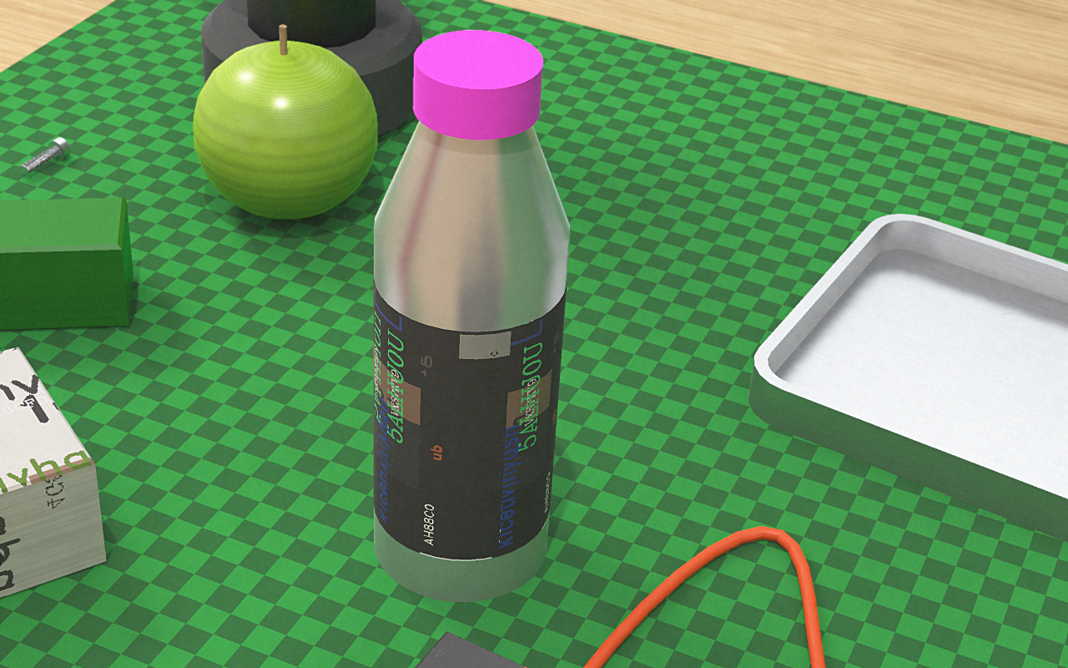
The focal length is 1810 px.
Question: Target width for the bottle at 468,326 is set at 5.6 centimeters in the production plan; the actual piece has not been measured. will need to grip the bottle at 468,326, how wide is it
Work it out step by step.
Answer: Depth ≈ 44.9 cm
Opposite edges: (374, 316), (564, 316)
Size in the image = 564 − 374 = 190 px
Real size = depth × size in the image ÷ focal length = 44.9 × 190 ÷ 1810 = 4.7 cm
